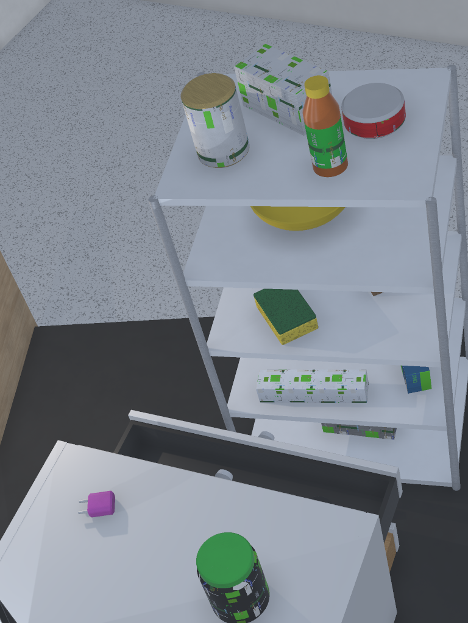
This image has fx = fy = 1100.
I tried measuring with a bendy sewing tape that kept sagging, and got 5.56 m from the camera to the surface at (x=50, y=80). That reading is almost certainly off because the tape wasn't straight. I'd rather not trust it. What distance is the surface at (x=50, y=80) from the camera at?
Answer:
4.48 m
